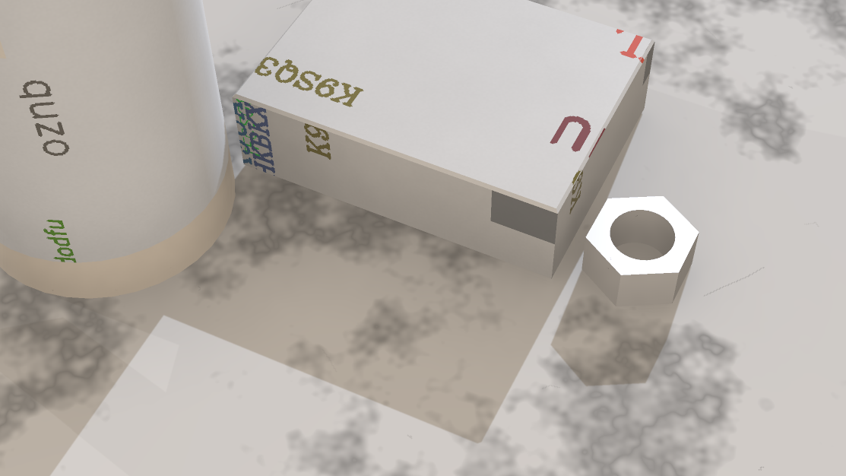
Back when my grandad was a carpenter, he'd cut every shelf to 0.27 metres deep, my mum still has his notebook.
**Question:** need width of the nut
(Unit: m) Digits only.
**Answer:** 0.027

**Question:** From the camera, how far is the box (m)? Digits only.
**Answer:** 0.36

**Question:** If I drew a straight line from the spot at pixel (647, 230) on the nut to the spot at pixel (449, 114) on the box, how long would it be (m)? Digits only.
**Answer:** 0.061

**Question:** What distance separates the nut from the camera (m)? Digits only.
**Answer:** 0.366

